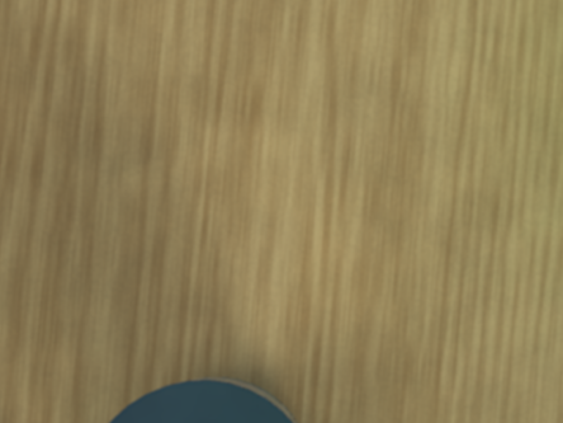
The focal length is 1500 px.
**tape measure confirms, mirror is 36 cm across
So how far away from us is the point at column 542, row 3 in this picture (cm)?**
The depth is 36.5 cm.

